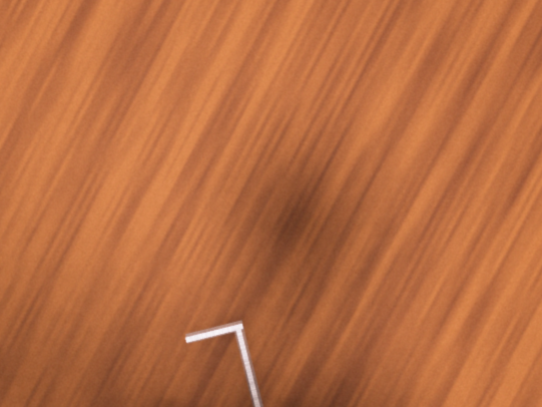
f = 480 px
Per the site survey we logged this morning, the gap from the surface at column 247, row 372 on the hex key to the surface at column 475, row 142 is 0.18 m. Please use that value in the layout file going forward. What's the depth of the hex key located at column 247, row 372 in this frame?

0.262 m from the camera.

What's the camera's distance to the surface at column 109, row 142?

It's 0.266 m away.

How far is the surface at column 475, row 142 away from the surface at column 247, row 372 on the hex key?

0.18 m, as you mentioned.

